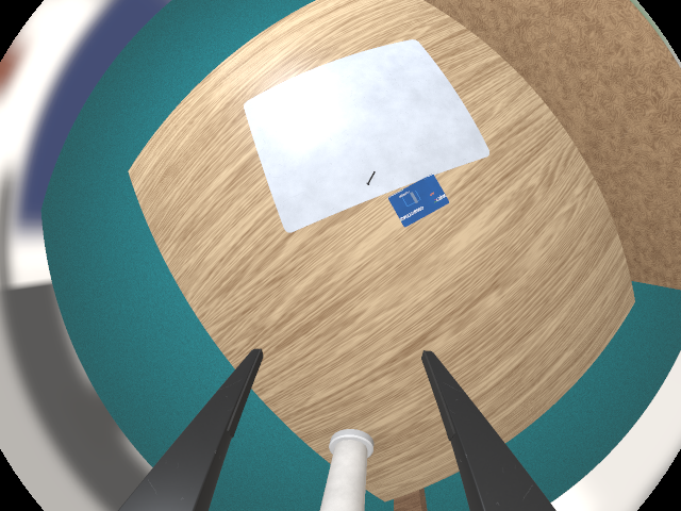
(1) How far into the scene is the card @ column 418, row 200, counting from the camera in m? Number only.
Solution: 0.36
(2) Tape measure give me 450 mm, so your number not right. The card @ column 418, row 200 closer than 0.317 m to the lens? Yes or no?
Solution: No.
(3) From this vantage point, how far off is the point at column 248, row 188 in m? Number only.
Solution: 0.498
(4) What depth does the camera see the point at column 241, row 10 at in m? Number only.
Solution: 1.67
